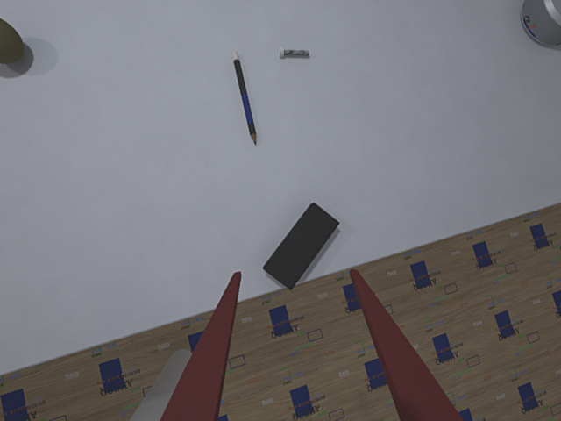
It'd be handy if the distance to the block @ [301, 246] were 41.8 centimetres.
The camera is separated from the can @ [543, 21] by 32.7 centimetres.
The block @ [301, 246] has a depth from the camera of 26.1 centimetres.
